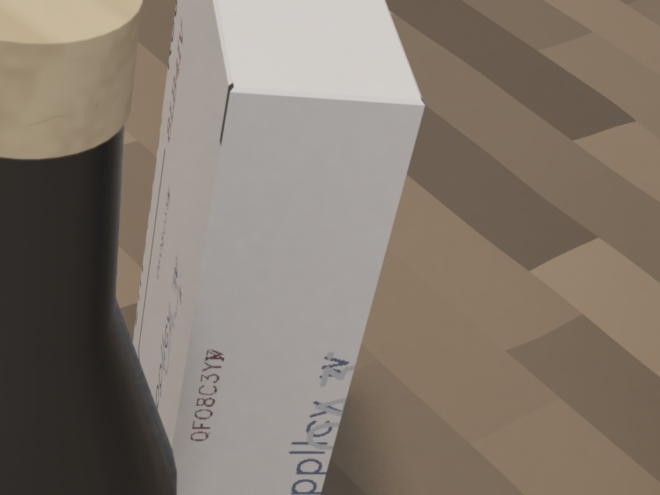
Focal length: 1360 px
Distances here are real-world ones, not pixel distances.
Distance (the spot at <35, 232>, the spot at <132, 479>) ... 5.3 cm.
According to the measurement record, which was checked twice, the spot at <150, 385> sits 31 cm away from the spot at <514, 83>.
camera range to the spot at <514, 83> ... 62.7 cm.
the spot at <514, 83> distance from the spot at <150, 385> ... 31 cm.
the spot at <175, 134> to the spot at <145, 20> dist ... 28.2 cm.
